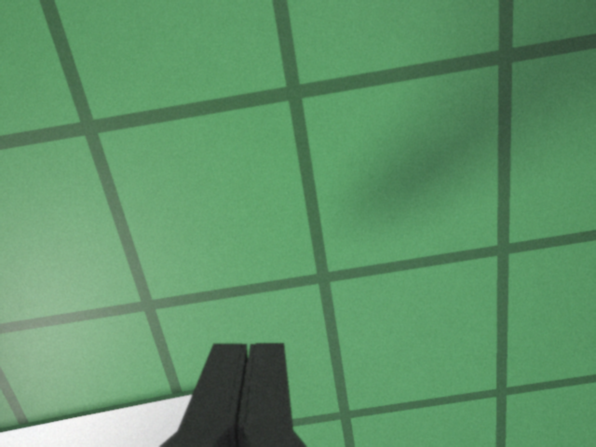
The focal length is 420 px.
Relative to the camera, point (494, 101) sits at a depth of 11.1 centimeters.
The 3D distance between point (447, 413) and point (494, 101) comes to 10.7 centimeters.
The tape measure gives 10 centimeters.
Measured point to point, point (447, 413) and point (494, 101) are 10 centimeters apart.
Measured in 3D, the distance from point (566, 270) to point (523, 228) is 2 centimeters.
